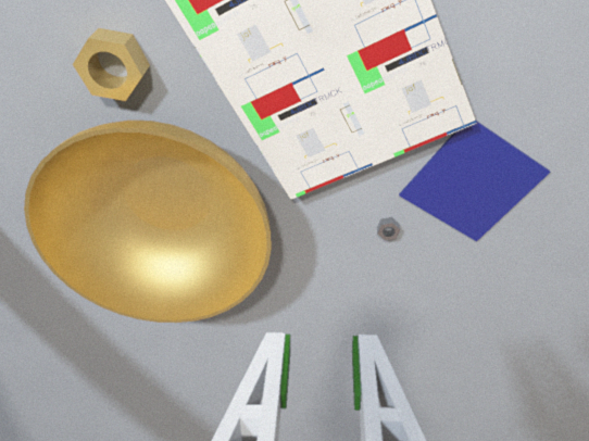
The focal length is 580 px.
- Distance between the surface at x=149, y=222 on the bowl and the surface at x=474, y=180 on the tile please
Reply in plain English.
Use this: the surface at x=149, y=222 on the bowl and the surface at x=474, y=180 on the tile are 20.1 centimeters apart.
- The Euclidean distance from the surface at x=149, y=222 on the bowl to the surface at x=474, y=180 on the tile measures 20.1 centimeters.
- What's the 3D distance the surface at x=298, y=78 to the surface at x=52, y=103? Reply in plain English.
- Measured in 3D, the distance from the surface at x=298, y=78 to the surface at x=52, y=103 is 14 centimeters.
